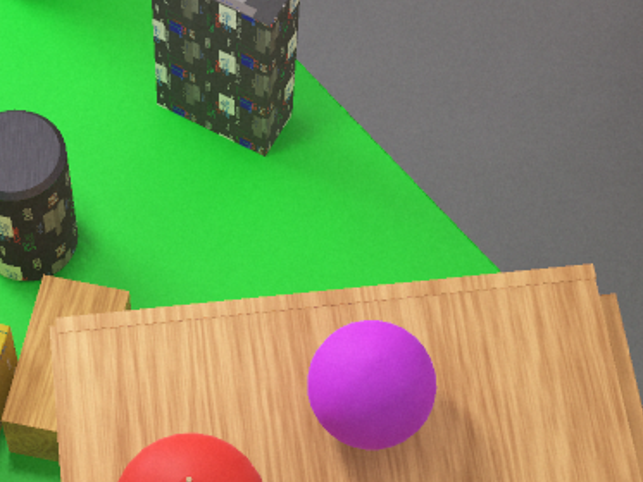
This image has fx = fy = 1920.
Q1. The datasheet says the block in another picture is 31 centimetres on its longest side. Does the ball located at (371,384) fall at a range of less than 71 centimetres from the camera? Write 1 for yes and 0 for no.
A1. 0

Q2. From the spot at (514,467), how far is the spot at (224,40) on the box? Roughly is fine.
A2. Approx. 41 centimetres

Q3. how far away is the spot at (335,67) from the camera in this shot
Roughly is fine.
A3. Approx. 227 centimetres

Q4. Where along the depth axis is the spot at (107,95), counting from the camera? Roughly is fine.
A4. Approx. 136 centimetres

